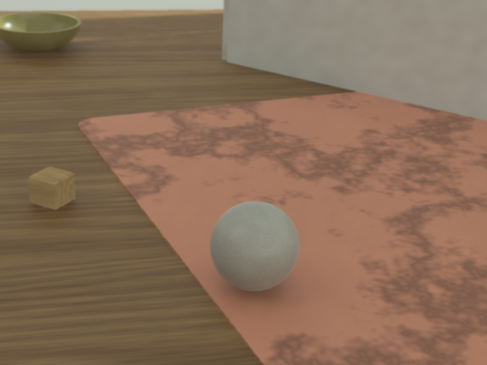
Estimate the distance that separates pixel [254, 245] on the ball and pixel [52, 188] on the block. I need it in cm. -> 14.7 centimetres
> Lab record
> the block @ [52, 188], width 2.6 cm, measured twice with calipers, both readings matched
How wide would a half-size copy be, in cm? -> 1.3 centimetres
